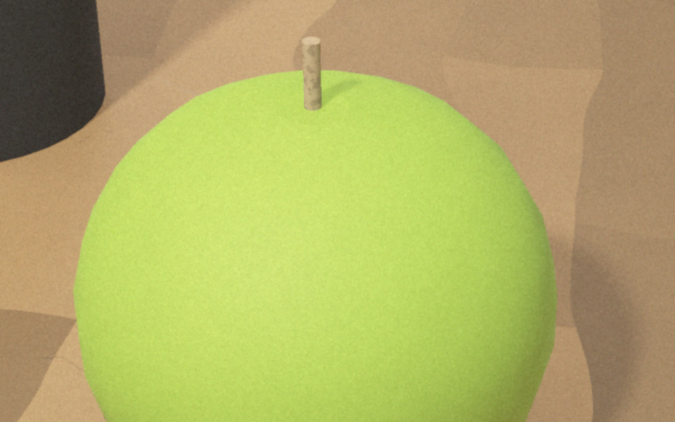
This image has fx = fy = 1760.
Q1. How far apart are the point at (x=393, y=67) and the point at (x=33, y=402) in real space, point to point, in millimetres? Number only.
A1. 137

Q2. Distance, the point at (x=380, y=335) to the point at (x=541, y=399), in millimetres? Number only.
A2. 74

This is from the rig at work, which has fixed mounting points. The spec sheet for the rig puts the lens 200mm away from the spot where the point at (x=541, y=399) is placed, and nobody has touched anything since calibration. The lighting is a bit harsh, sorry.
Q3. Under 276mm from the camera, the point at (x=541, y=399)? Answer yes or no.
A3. Yes

